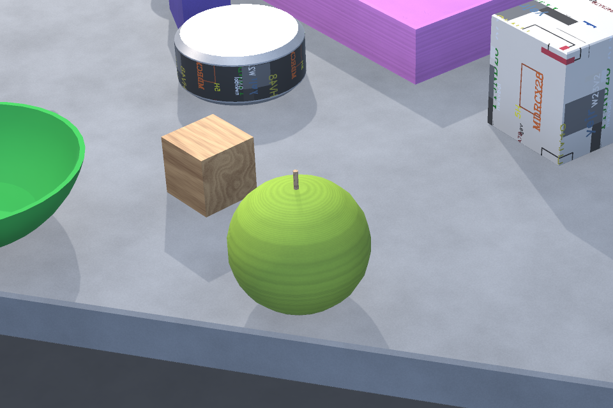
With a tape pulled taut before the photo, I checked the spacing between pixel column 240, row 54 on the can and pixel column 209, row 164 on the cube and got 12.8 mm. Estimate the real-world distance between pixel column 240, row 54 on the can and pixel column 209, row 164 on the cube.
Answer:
Roughly 12.8 centimeters. The 12.8 mm figure must have the wrong number or unit.
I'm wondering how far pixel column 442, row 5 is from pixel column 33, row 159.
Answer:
Close to 33.7 centimeters.
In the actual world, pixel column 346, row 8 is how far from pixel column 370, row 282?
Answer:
My estimate is 27.4 centimeters.
